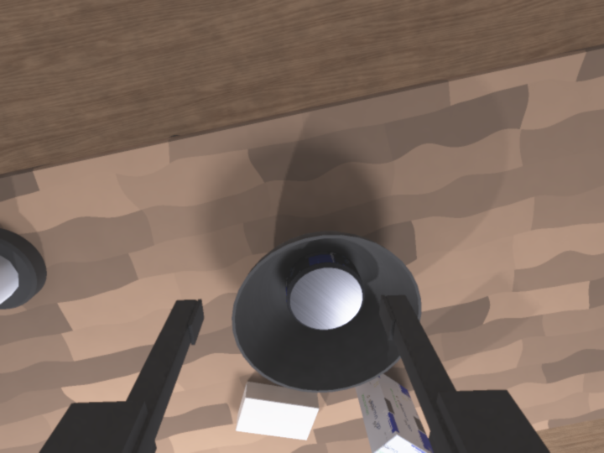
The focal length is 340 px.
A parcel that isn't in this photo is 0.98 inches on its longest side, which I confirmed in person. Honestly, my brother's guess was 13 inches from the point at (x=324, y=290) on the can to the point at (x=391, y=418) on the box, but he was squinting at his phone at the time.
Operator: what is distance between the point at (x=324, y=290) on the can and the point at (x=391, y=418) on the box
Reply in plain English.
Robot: Going straight from the point at (x=324, y=290) on the can to the point at (x=391, y=418) on the box covers 6.8 inches.
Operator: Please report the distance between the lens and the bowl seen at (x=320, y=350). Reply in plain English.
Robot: Relative to the camera, the bowl seen at (x=320, y=350) sits at a depth of 15.9 inches.
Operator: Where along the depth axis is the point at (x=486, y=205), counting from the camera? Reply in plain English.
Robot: The camera is separated from the point at (x=486, y=205) by 15 inches.
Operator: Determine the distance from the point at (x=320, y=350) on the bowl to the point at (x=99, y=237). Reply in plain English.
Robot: The segment joining the point at (x=320, y=350) on the bowl and the point at (x=99, y=237) has a length of 10.8 inches.
